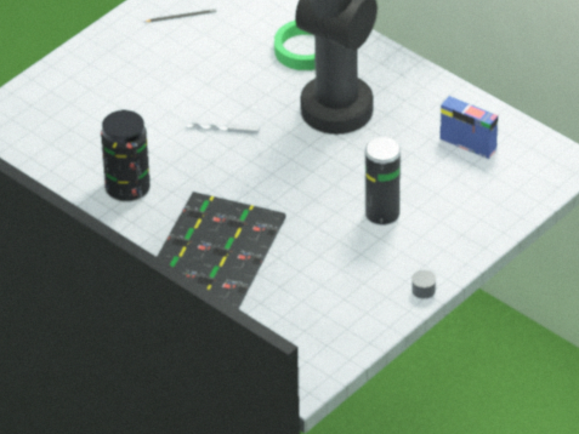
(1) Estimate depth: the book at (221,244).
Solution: Somewhere near 14.5 ft.
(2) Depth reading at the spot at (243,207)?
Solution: Its depth is about 14.7 ft.
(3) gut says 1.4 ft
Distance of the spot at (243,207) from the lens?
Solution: Around 14.7 ft.
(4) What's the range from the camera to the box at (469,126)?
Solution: Around 14.9 ft.
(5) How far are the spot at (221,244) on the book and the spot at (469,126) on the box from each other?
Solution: 1.4 ft or so.
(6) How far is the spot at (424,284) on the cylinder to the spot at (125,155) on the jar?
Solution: I get 1.6 ft.
